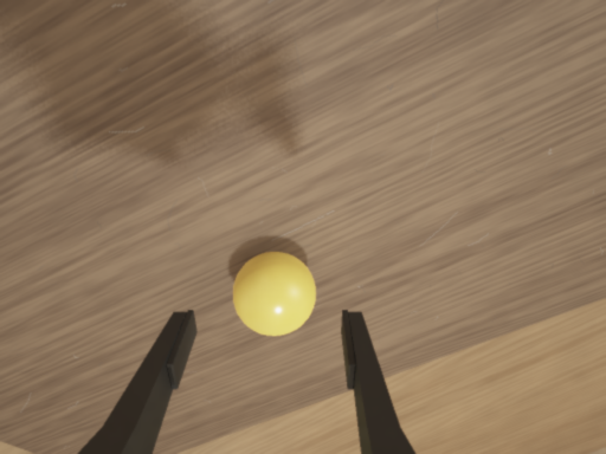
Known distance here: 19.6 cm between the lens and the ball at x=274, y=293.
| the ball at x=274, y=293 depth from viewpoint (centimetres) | 19.6 |
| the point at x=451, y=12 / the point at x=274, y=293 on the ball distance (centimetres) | 14.5 |
